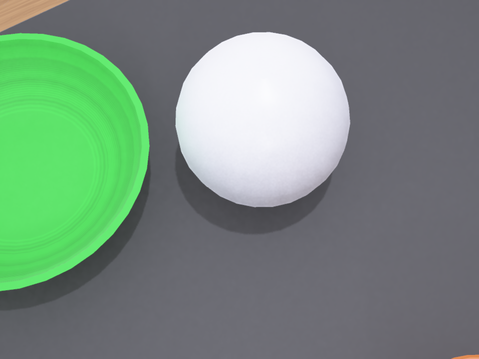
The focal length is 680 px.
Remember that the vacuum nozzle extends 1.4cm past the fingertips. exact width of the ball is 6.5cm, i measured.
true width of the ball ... 6.5cm.
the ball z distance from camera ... 23.4cm.
